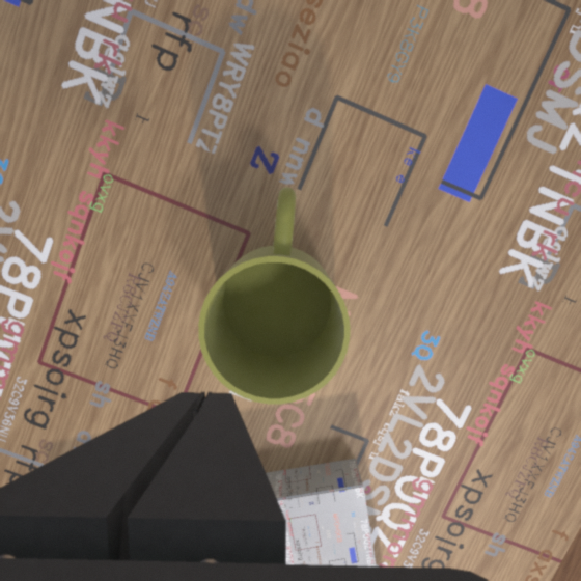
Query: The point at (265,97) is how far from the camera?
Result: Estimated at 31 centimetres.
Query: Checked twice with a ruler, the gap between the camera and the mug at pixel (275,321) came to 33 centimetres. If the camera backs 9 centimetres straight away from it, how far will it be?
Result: That would be 42 centimetres.
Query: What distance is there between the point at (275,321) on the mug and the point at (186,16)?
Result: It comes to 20 centimetres.
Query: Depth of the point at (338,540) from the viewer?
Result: Depth: 32 centimetres.
